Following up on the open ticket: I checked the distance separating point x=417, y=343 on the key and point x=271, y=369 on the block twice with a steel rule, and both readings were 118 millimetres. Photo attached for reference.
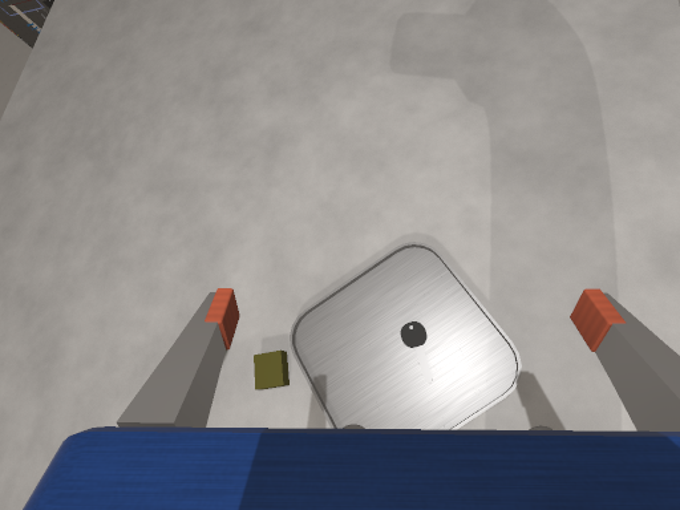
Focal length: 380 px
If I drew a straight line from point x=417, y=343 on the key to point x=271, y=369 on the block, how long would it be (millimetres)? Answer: 118
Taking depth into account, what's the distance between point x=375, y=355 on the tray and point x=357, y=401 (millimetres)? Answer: 37
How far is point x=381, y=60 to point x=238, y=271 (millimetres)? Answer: 261
